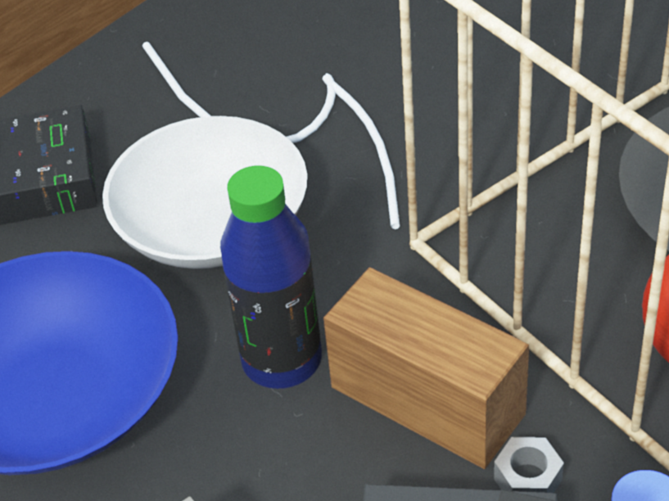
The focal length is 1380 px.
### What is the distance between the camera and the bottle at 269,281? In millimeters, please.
About 742 mm

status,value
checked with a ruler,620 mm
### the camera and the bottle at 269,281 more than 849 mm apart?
No

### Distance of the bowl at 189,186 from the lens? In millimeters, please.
About 773 mm

